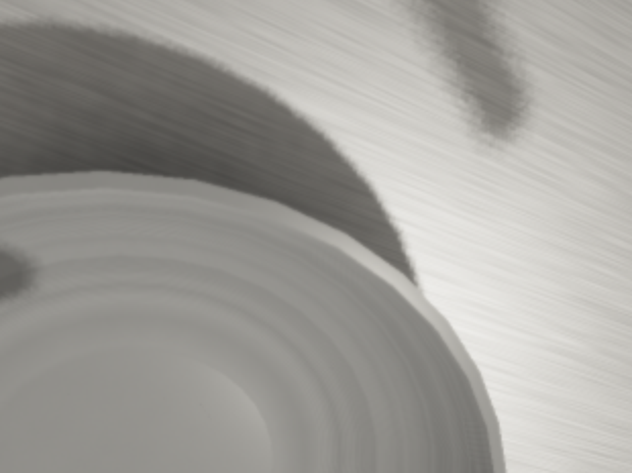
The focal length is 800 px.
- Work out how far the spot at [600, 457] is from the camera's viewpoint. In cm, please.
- 22.9 centimeters.
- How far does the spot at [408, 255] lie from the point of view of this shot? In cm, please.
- 19.8 centimeters.
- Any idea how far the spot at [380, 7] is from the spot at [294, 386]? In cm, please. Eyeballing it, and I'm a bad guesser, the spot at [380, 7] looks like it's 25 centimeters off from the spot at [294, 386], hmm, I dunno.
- 9.2 centimeters.
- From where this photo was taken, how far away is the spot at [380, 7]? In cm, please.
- 17.9 centimeters.
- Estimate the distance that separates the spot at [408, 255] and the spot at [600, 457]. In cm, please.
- 9.4 centimeters.
